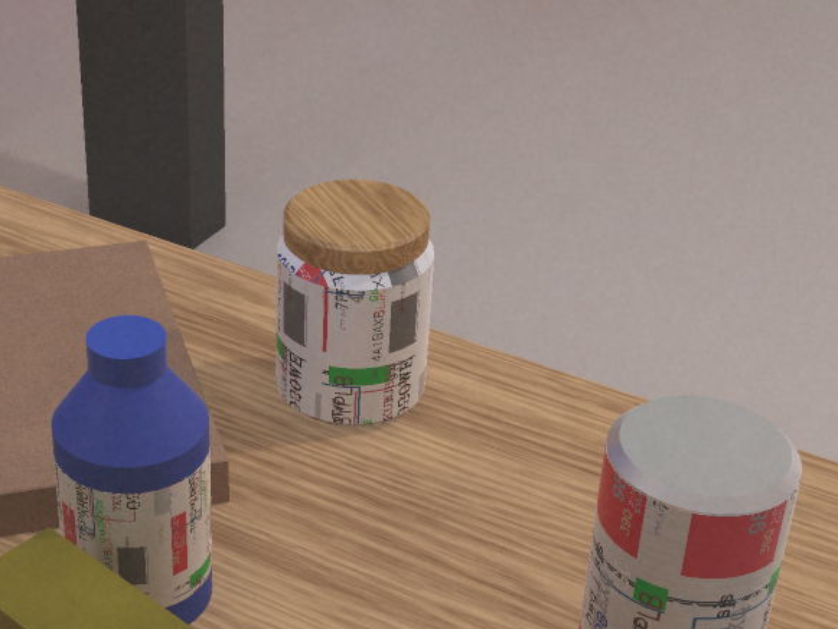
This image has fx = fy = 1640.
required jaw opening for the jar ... 2.8 in
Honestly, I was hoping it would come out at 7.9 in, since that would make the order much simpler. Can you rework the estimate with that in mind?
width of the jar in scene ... 2.8 in
